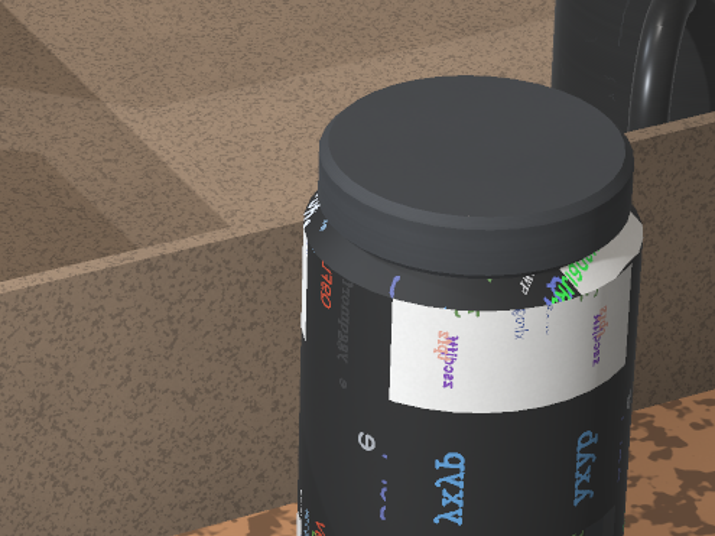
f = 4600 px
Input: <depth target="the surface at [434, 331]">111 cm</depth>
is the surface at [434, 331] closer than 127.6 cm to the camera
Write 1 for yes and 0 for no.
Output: 1
